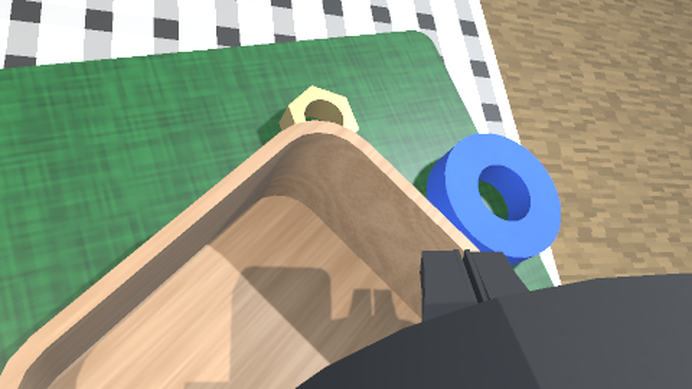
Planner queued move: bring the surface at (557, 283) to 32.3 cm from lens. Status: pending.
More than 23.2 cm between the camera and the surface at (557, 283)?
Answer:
yes
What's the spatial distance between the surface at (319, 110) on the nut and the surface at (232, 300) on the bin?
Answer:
Measured point to point, the surface at (319, 110) on the nut and the surface at (232, 300) on the bin are 10.6 cm apart.
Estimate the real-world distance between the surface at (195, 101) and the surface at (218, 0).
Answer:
The 3D distance between the surface at (195, 101) and the surface at (218, 0) comes to 6.8 cm.
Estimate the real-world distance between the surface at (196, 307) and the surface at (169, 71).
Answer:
Measured point to point, the surface at (196, 307) and the surface at (169, 71) are 11.7 cm apart.
